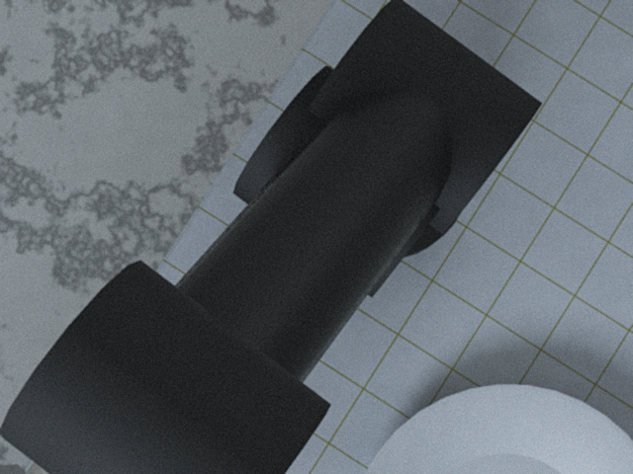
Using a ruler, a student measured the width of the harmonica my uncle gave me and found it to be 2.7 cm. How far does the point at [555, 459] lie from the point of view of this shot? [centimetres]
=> 59.4
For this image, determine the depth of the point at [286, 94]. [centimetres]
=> 61.3
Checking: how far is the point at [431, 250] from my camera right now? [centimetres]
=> 60.7
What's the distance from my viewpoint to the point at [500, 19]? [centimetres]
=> 61.6
